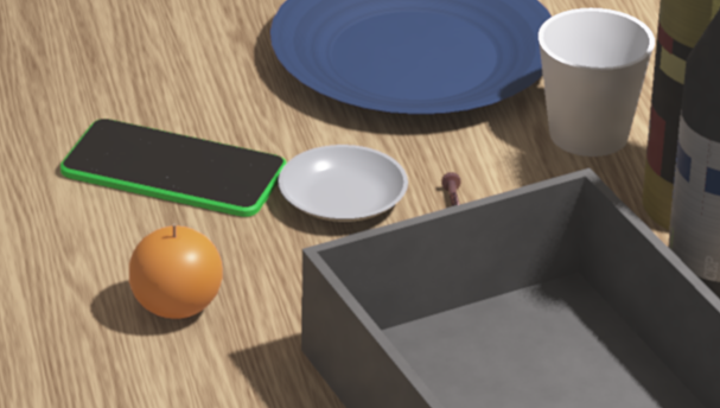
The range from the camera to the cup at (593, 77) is 6.8 feet.
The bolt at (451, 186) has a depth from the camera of 6.8 feet.
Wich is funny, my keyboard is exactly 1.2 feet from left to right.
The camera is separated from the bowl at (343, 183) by 6.8 feet.
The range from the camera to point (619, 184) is 6.9 feet.
